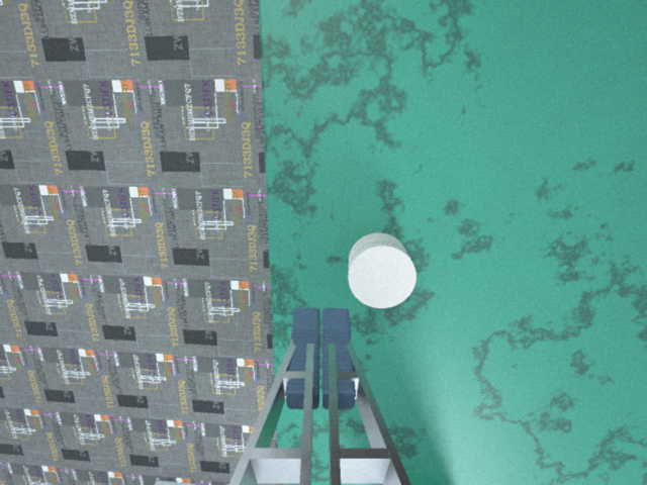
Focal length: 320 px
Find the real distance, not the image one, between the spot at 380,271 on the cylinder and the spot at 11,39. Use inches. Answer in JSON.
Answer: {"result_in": 49.7}
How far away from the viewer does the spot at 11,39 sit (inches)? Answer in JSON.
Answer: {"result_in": 35}
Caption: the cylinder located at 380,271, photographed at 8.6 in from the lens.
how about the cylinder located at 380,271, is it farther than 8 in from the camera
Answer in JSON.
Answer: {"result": true}
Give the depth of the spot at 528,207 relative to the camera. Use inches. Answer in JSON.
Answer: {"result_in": 9.1}
